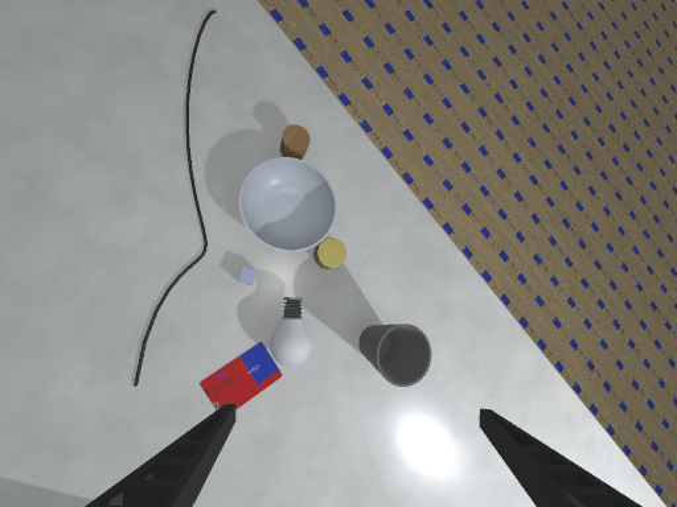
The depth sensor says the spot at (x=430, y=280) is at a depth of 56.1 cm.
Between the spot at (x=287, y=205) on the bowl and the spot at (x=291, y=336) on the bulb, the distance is 21.2 cm.
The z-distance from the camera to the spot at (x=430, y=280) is 56.1 cm.
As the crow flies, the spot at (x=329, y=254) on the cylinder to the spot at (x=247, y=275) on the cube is 13 cm.
